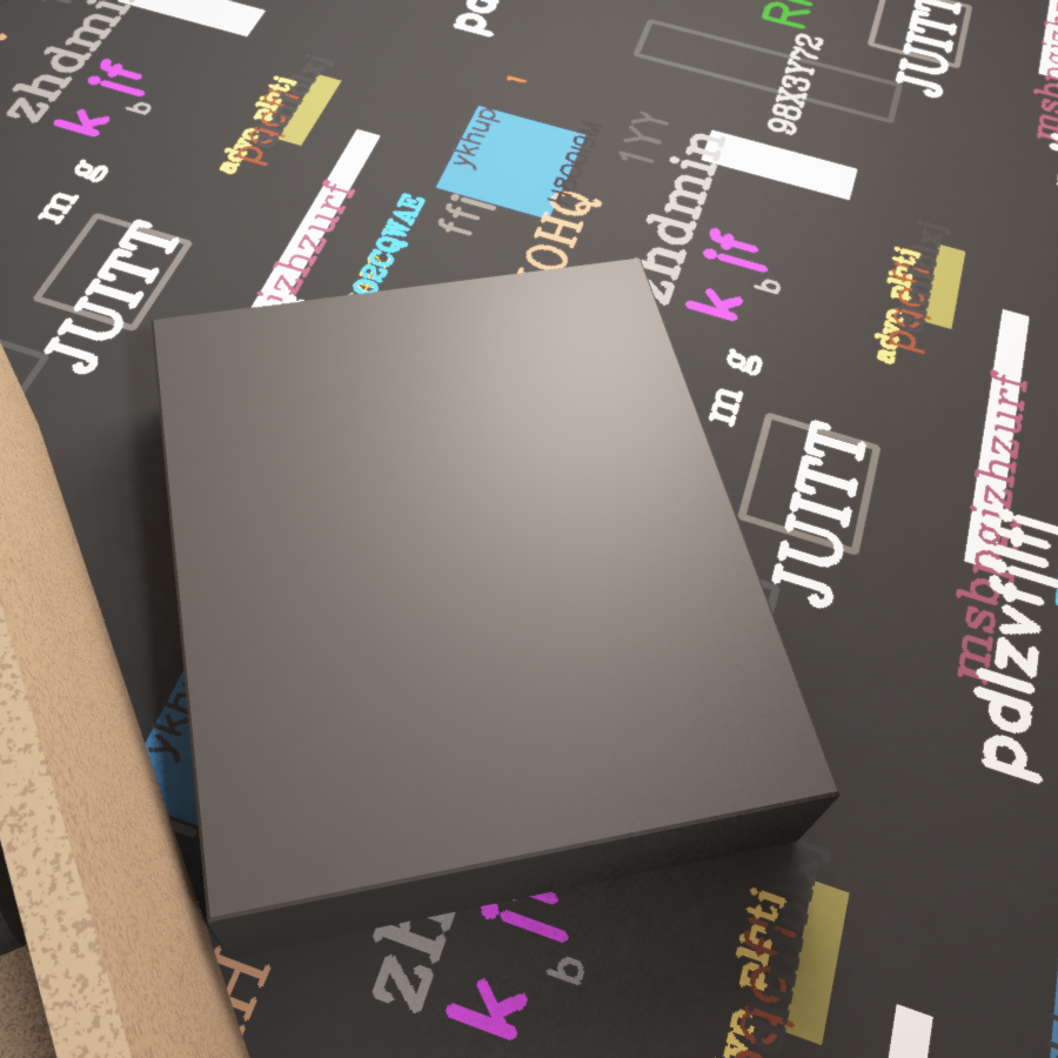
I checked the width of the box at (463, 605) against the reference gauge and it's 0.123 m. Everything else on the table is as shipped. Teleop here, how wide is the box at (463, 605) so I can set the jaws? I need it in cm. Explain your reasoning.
True size ≈ 12.3 cm (from the question)
So the width is 12.3 cm.
